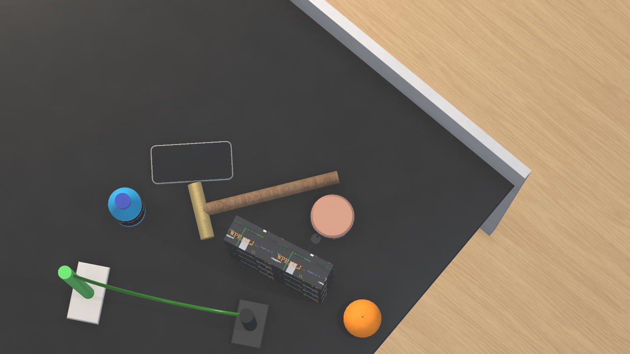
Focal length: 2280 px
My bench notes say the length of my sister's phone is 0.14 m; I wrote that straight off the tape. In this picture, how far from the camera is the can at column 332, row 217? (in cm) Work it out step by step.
Real size ≈ 8.4 cm
Edges: (310, 216), (354, 216)
Apparent size = 354 - 310 = 44 px
Depth = focal length * real size / apparent size = 2280 * 8.4 / 44 = 435.3 cm
